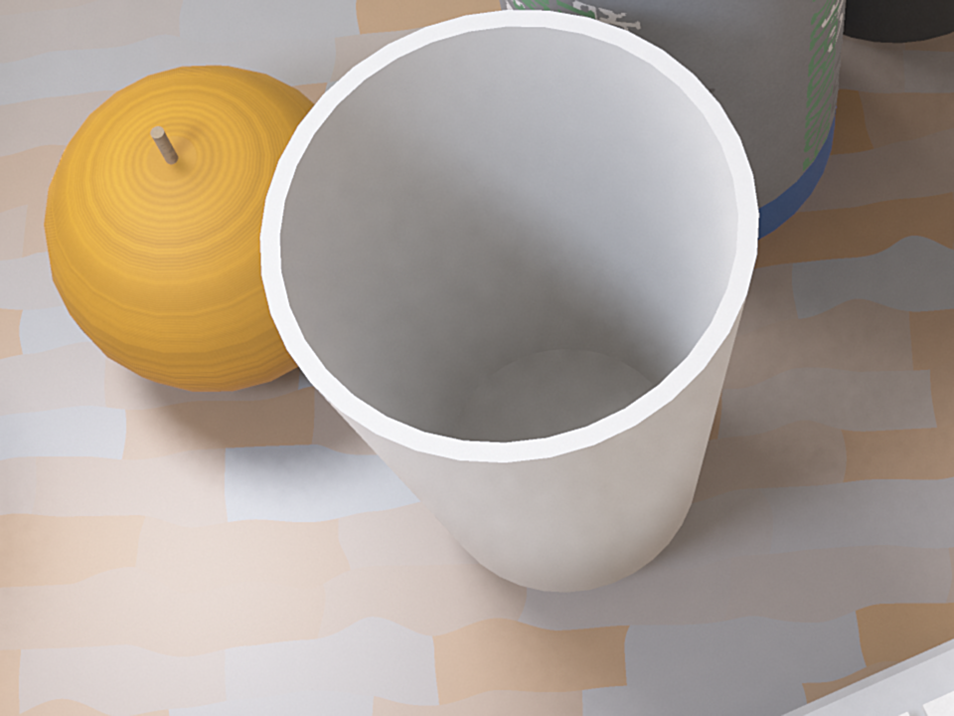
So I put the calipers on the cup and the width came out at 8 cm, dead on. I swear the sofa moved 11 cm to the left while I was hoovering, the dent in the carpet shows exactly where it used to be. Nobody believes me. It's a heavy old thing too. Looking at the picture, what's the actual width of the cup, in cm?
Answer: 8 cm
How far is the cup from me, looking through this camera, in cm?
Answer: 42 cm
